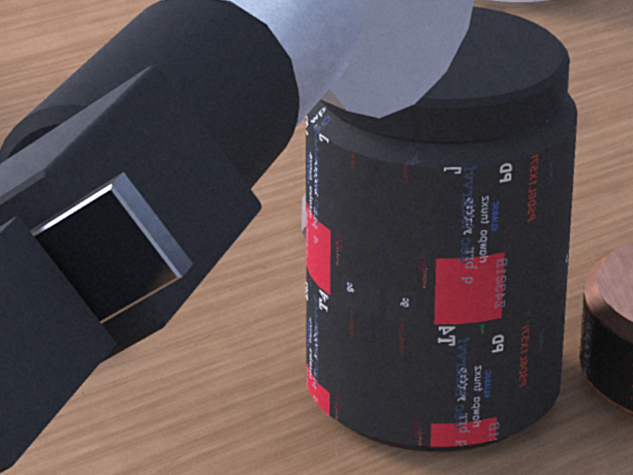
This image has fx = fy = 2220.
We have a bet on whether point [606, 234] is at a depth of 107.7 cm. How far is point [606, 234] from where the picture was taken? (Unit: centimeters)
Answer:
Around 85 cm
